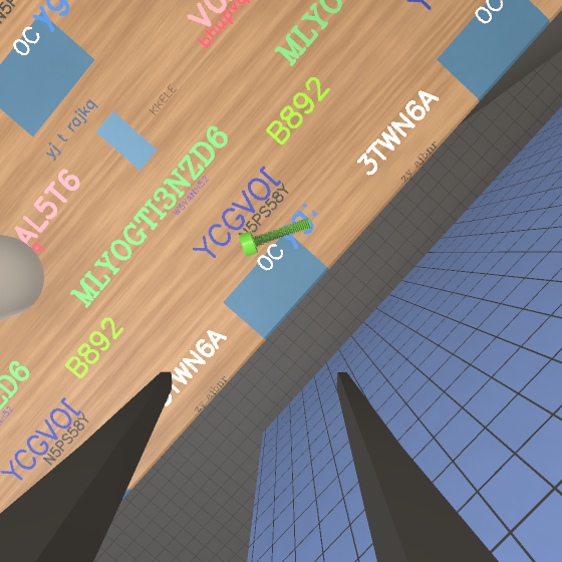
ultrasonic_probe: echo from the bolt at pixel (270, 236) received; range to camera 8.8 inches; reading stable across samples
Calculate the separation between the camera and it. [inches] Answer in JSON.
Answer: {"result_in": 8.8}
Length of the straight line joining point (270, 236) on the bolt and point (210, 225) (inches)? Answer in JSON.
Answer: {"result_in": 1.6}
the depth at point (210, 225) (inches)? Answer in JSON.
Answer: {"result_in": 9.2}
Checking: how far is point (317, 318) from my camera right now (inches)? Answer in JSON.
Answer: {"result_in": 32.4}
